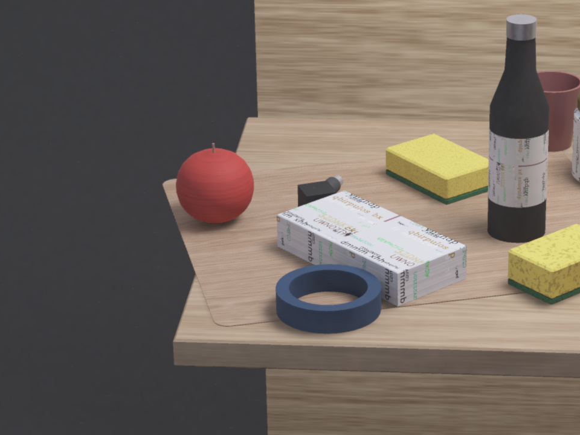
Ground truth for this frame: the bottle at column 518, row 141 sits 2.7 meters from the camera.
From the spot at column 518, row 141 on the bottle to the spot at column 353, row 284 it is 0.3 meters.
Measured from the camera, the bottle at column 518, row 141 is 2.7 meters away.
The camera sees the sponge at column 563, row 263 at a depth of 2.6 meters.
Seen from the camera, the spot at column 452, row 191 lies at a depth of 2.9 meters.
